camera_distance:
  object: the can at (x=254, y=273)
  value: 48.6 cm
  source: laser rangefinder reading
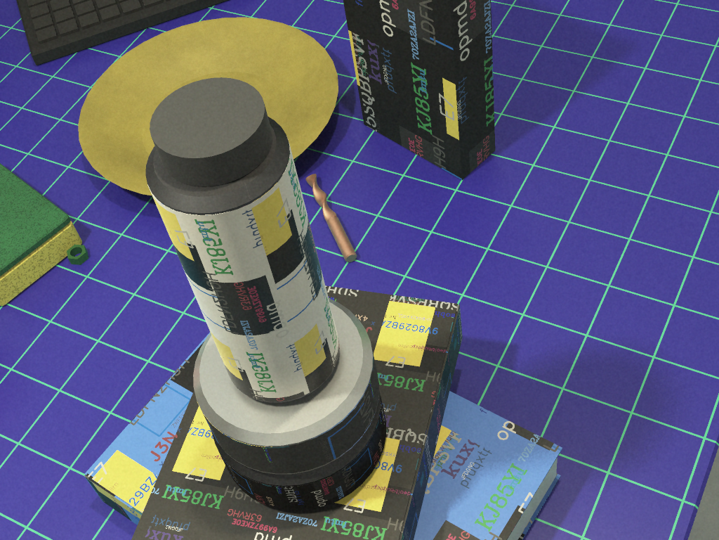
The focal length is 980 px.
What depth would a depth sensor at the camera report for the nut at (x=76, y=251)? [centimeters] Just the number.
92.7
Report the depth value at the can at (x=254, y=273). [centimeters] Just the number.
48.6
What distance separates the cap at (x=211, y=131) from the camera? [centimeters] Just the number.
44.8
